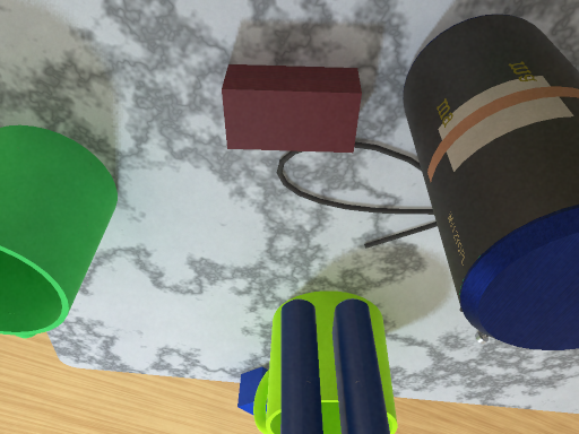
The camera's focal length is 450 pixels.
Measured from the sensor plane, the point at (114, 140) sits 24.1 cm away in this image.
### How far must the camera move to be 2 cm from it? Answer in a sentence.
That would be 22.1 cm.

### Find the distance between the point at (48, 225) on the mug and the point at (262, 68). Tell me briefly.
12.2 cm

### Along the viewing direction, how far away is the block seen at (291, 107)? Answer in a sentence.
The camera is 19.7 cm from the block seen at (291, 107).

